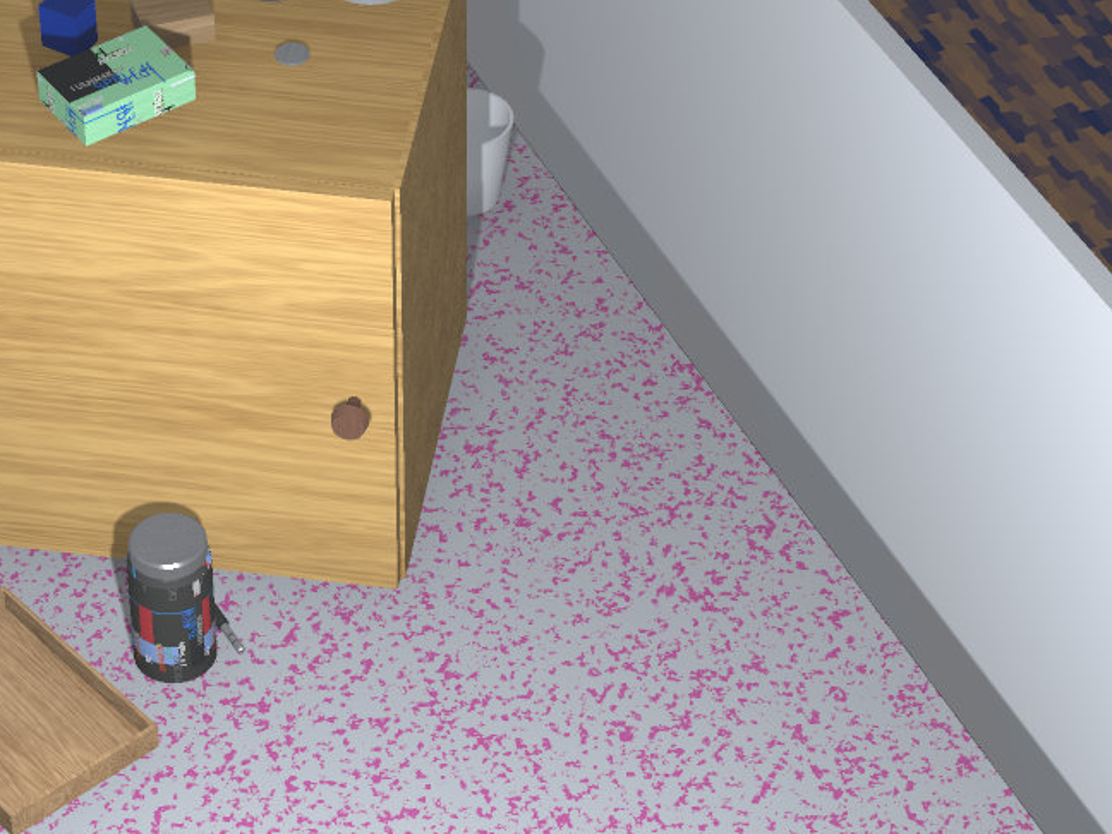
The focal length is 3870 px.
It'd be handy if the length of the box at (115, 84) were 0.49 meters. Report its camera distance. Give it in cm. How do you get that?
True size ~ 9.8 cm
Edges: (52, 112), (180, 58)
Size in the image = sqrt((180 - 52)**2 + (112 - 58)**2) = 139 px
Distance = focal length * true size / size in the image = 3870 * 9.8 / 139 = 272.8 cm
